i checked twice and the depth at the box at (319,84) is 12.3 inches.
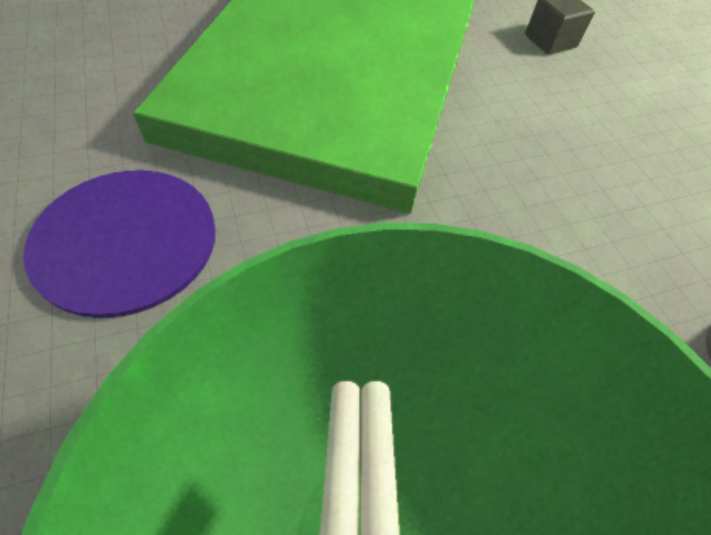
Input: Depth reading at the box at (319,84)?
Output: 12.3 inches
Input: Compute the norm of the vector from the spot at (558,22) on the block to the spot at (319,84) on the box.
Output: 8.2 inches
